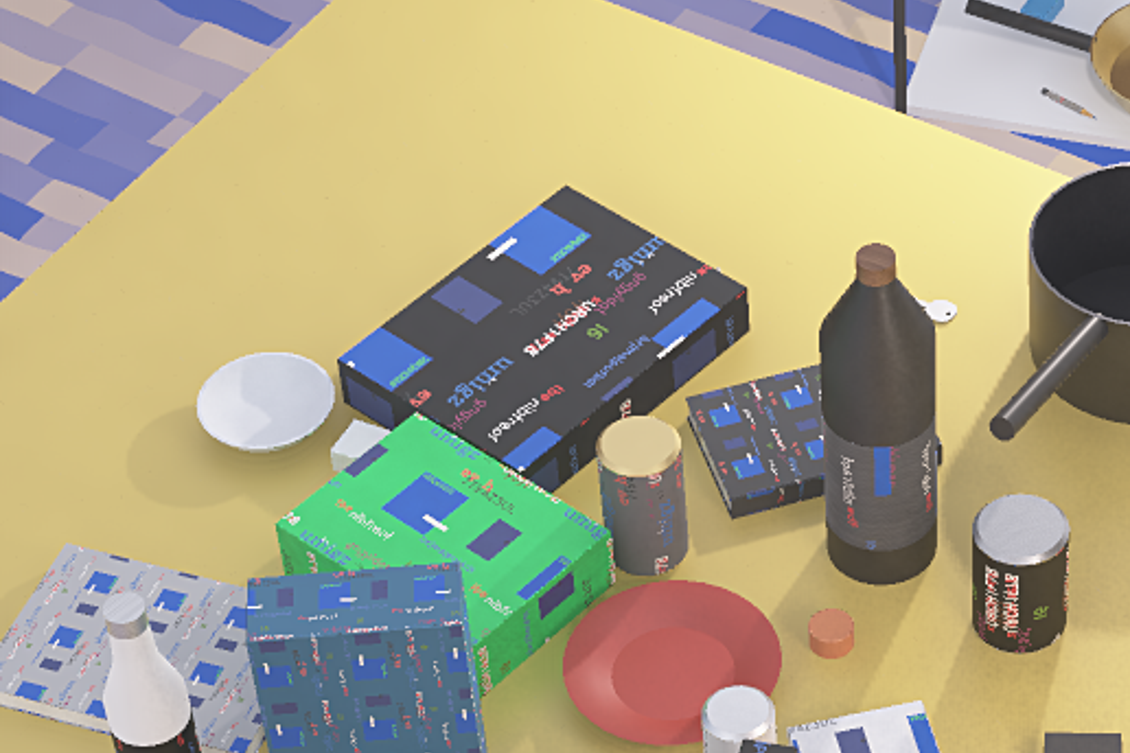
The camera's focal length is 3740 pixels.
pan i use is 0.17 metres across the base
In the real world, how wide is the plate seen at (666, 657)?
Just about 0.17 metres.

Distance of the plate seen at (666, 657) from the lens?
I'd say 2.9 metres.

